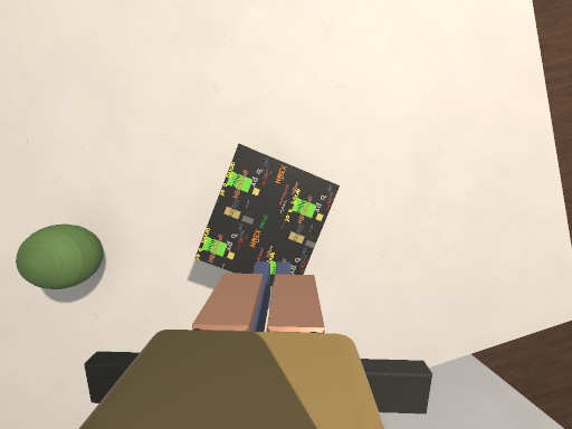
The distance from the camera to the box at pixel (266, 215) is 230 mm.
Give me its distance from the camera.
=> 230 mm
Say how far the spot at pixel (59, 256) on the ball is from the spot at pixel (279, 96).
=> 269 mm
